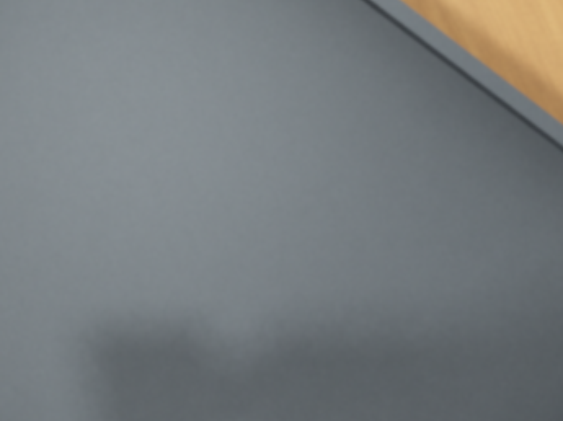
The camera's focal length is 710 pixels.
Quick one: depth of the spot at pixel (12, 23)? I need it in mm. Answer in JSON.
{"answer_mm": 157}
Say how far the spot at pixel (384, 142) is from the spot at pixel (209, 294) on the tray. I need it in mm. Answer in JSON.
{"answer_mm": 54}
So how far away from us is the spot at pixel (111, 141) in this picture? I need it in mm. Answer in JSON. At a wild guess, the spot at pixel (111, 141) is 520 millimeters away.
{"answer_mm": 162}
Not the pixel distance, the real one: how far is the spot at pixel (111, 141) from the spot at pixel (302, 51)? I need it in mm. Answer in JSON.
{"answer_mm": 46}
